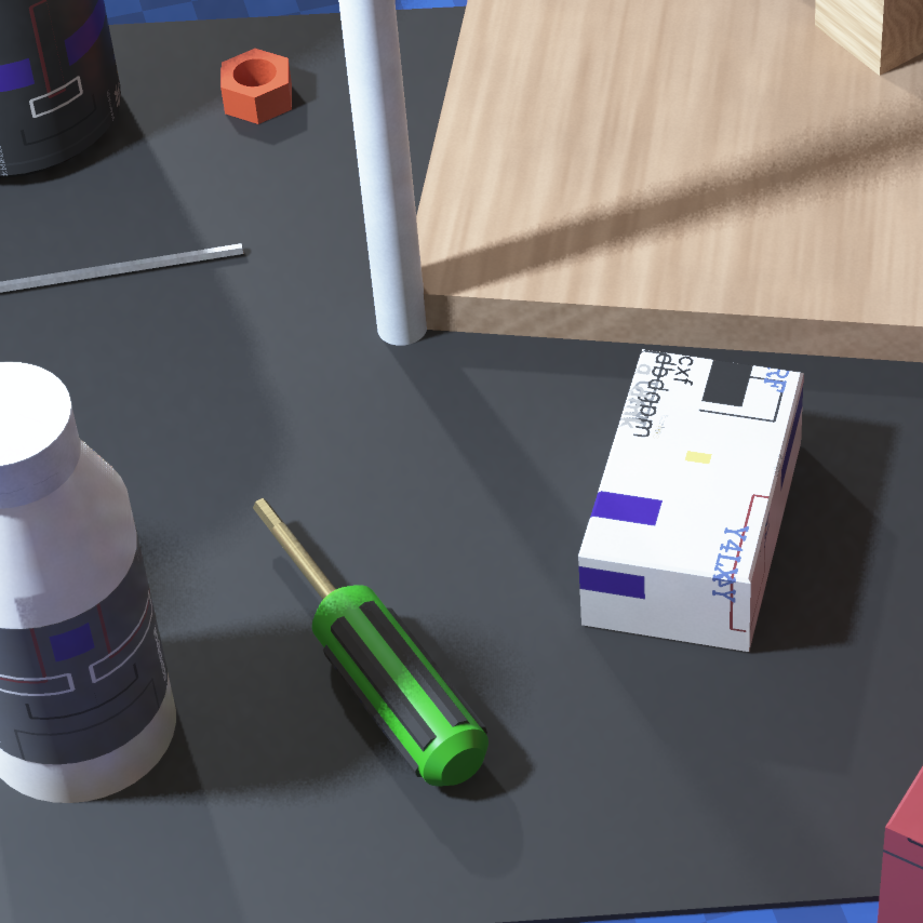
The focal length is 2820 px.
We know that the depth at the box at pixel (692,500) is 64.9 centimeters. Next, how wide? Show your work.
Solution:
Depth ≈ 64.9 cm (from the question)
Opposite edges: (603, 477), (780, 520)
Size in pixels = sqrt((780 - 603)^2 + (520 - 477)^2) = 182 px
Physical size = depth * size in pixels / focal length = 64.9 * 182 / 2820 = 4.2 cm
